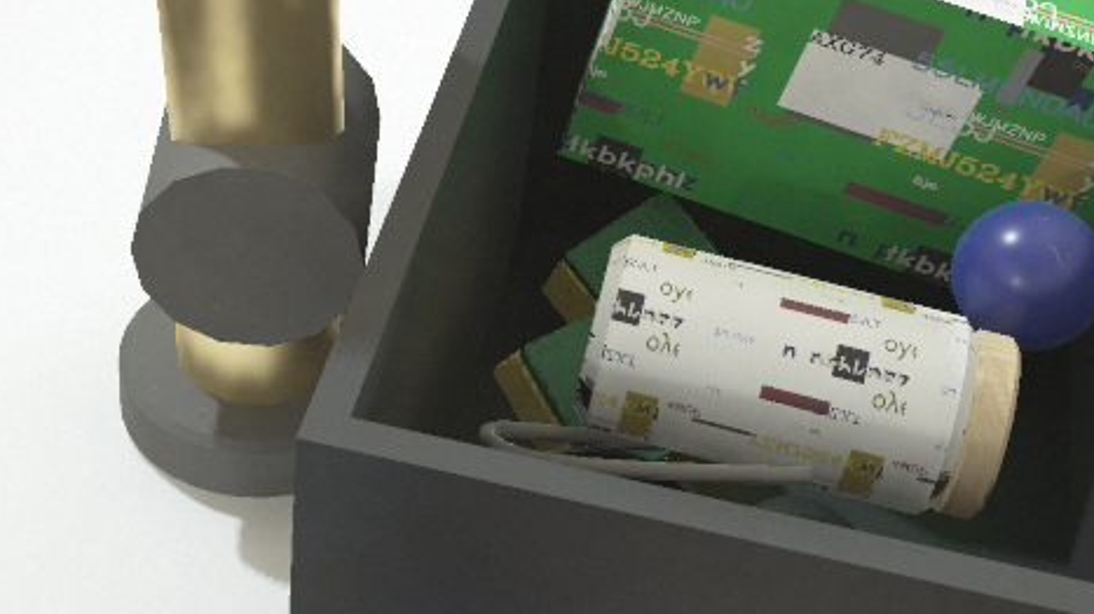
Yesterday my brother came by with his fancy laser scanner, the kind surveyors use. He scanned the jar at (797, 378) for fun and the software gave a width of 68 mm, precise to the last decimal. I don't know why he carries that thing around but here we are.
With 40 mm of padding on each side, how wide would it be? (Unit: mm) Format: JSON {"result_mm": 148}
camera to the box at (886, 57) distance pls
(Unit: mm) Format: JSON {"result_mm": 866}
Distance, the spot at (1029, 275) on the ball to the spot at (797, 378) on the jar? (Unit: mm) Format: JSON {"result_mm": 97}
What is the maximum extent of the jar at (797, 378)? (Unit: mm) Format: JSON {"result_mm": 148}
